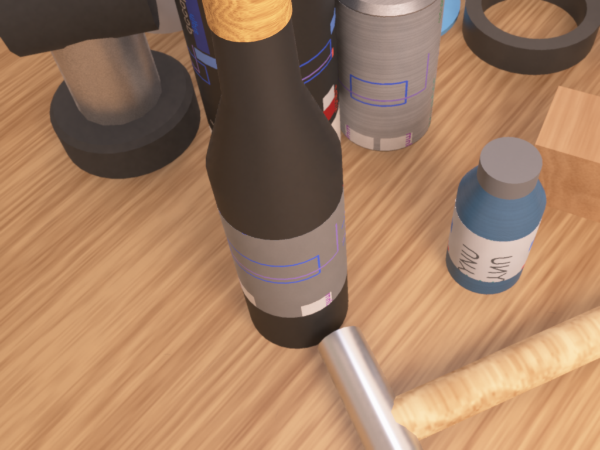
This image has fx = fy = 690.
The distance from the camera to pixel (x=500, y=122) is 48.6 cm.
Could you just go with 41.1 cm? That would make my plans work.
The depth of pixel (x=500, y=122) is 48.6 cm.
